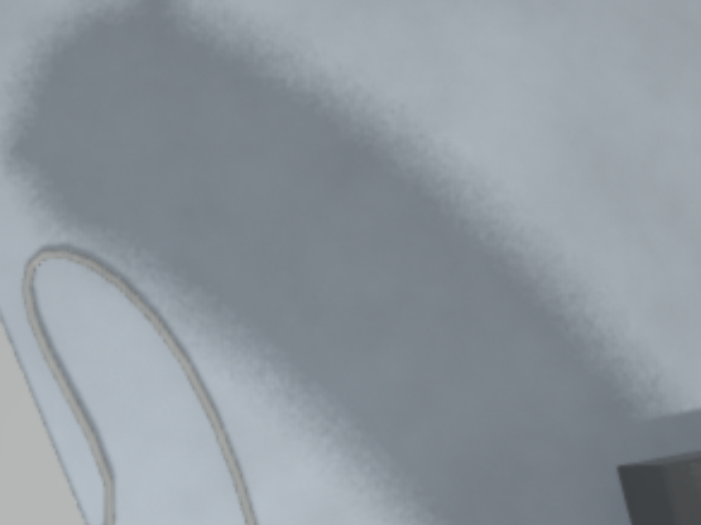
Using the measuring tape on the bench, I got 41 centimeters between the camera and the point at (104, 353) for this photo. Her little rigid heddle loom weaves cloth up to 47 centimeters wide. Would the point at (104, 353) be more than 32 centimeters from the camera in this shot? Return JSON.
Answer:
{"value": true}
